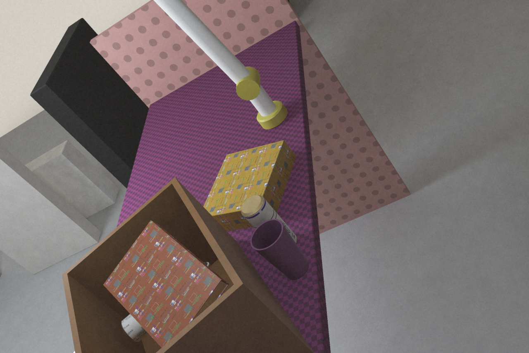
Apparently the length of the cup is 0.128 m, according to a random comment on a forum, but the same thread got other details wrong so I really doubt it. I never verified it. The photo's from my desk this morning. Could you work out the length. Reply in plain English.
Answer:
Approximately 0.127 m.
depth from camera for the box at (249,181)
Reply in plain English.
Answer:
Roughly 1.347 m from the viewpoint.
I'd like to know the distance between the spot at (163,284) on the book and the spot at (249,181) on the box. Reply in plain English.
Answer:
Around 0.402 m, point to point.
